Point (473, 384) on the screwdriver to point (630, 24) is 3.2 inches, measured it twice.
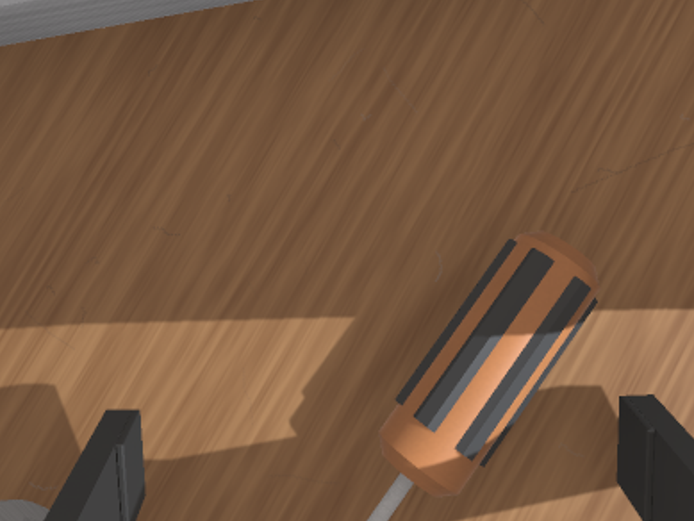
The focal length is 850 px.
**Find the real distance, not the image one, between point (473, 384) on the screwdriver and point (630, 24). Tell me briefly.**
The straight-line distance between point (473, 384) on the screwdriver and point (630, 24) is 3.2 inches.

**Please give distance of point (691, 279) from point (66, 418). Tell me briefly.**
From point (691, 279) to point (66, 418) it is 4.9 inches.

